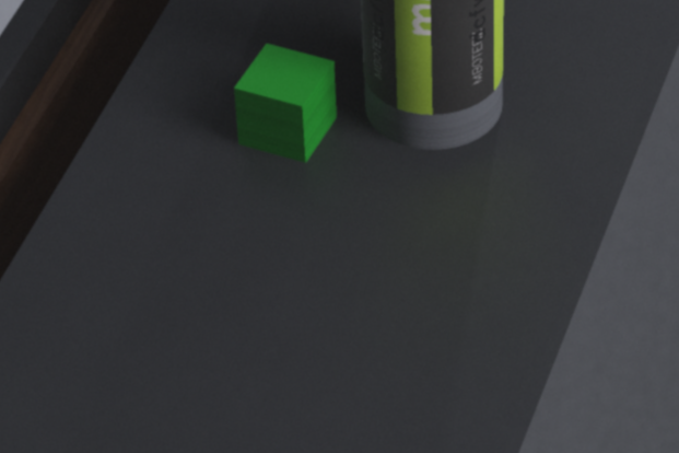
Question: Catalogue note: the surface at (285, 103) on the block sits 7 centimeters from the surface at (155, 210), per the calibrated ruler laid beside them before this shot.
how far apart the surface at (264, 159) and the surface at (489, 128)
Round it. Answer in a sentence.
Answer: In the real scene, the surface at (264, 159) and the surface at (489, 128) are separated by 10 centimeters, point to point.

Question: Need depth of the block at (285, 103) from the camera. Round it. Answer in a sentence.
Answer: The distance from the camera to the block at (285, 103) is 118 centimeters.

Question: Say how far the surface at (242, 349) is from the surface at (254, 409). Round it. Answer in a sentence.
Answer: Measured in 3D, the distance from the surface at (242, 349) to the surface at (254, 409) is 3 centimeters.

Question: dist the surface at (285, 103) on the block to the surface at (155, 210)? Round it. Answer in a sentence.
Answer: The distance from the surface at (285, 103) on the block to the surface at (155, 210) is 7 centimeters.

